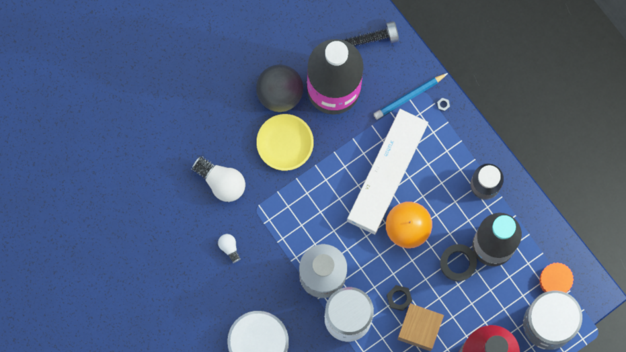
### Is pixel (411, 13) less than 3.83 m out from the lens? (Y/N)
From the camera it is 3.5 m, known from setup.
Y.

